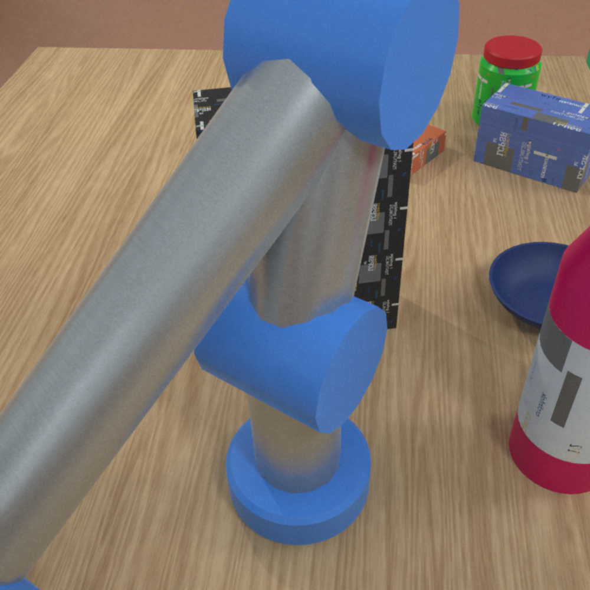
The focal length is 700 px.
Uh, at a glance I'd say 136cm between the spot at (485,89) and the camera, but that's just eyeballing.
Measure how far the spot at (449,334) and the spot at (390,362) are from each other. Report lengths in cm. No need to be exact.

~7cm

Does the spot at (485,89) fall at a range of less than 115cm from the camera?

yes

